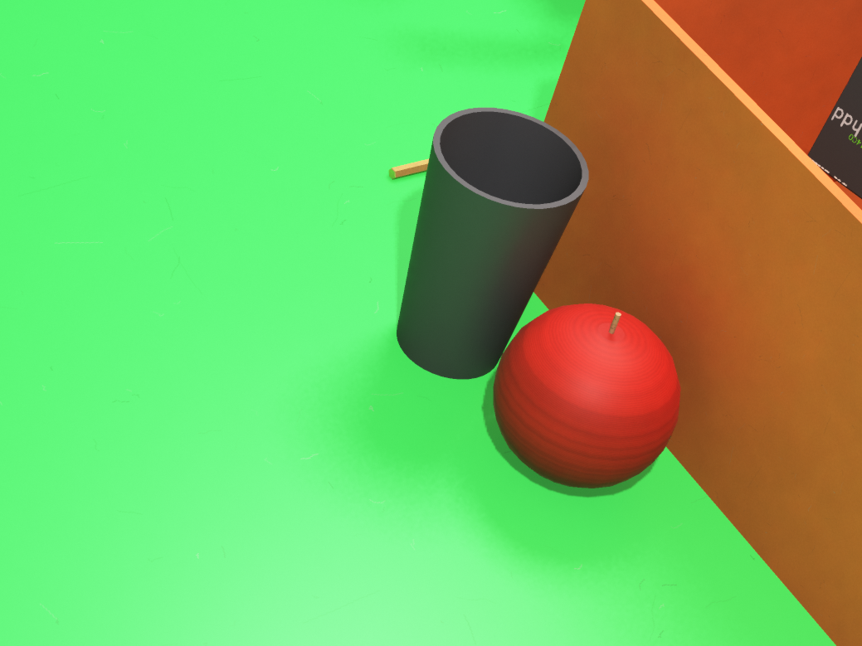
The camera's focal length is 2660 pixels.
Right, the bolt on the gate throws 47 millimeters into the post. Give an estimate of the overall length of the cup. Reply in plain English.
Probably 122 millimeters.
